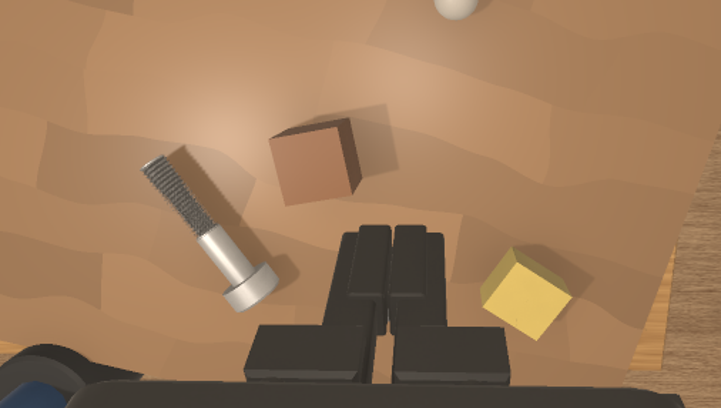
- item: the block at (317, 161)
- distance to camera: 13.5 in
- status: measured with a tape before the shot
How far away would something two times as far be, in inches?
27 in.

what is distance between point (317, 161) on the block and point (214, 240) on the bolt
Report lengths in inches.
4.1 in.

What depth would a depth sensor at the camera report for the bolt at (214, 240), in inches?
15.4 in.

